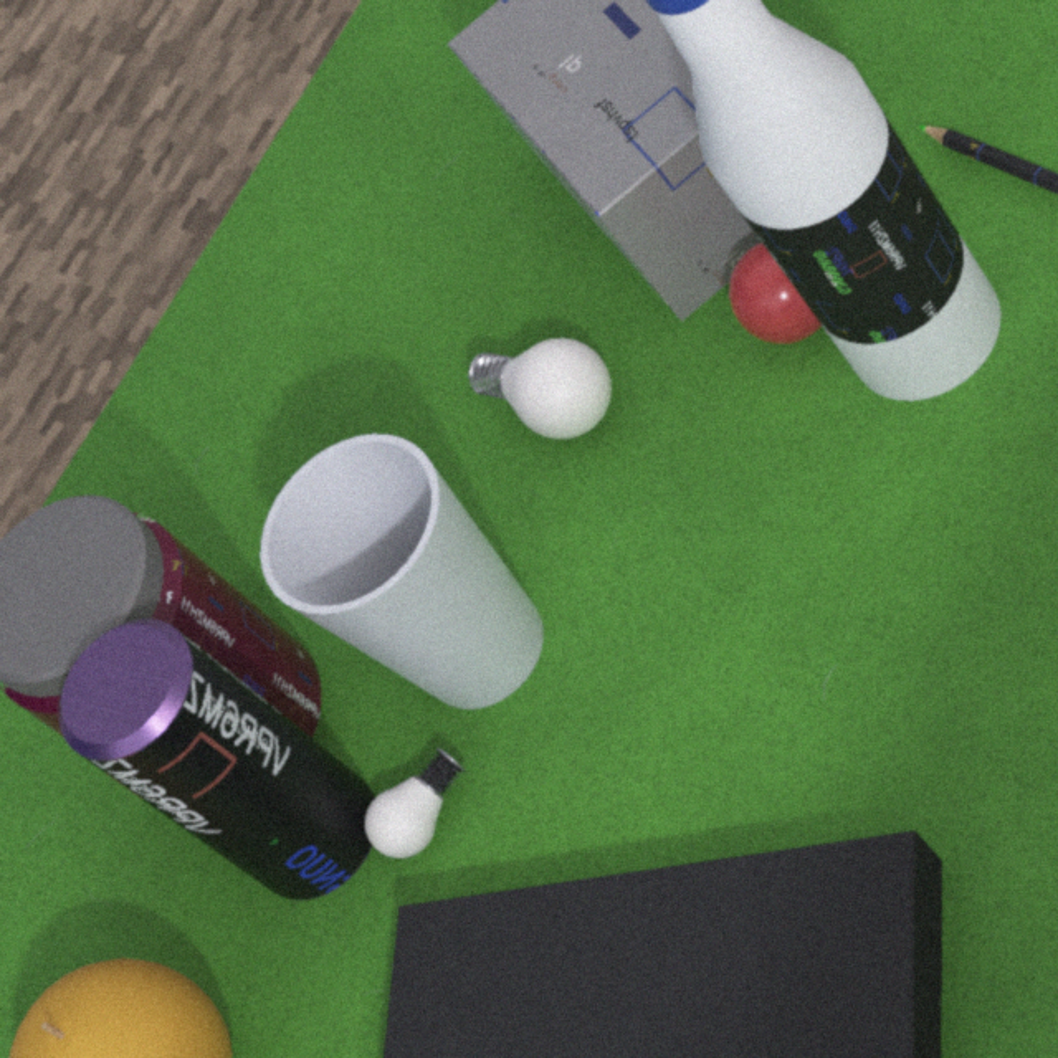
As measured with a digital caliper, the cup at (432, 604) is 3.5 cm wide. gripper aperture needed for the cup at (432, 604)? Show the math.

Actual size = 3.5 cm (your figure)
There's nothing to calculate: the width is 3.5 cm.
